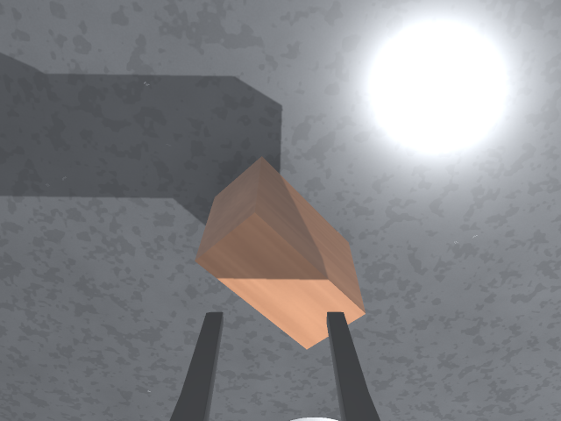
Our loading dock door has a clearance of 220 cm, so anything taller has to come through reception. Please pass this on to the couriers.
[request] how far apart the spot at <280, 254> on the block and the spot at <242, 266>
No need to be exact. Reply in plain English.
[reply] Around 2 cm, point to point.
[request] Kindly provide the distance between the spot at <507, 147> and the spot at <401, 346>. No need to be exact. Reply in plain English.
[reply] roughly 16 cm
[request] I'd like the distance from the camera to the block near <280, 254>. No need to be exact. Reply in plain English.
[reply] 18 cm, roughly.
